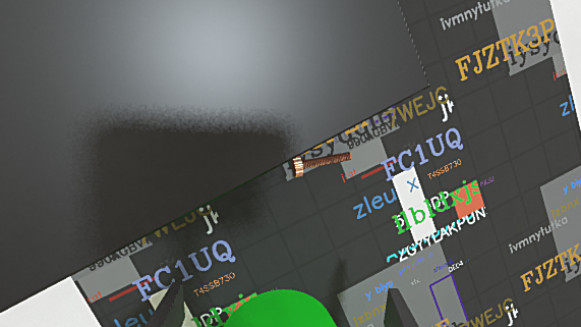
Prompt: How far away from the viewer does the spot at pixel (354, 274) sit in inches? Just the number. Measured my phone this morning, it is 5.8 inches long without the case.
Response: 8.5

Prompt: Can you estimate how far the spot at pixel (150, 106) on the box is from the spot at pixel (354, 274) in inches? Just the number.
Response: 6.3

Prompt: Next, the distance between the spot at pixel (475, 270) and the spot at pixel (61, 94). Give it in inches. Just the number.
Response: 9.7

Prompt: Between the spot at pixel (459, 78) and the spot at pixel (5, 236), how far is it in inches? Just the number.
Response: 8.8

